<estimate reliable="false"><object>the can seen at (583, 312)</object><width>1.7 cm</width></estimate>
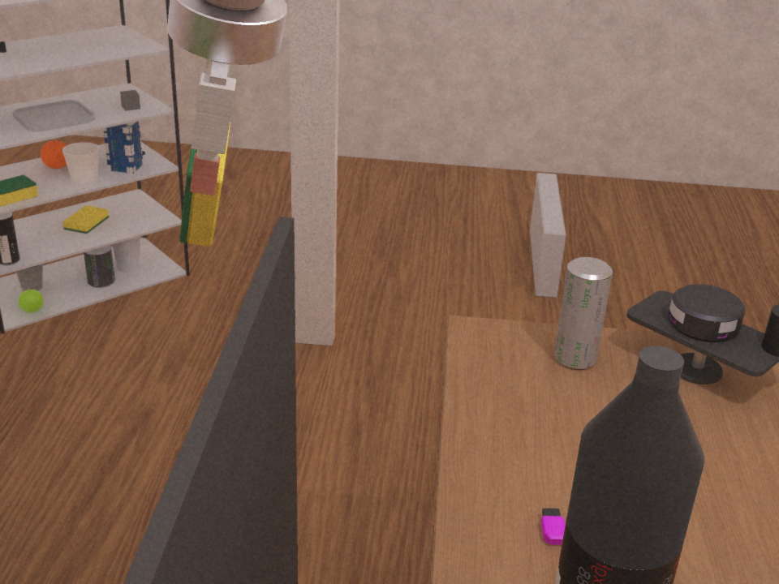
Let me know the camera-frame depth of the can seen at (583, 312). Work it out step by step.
True size ≈ 5.2 cm
Edge pixels: (561, 309), (604, 317)
Apparent size = √((604 − 561)² + (317 − 309)²) = 44 px
Focal length ≈ 970 px
Distance = focal length × true size ÷ apparent size = 970 × 5.2 ÷ 44 = 114.6 cm
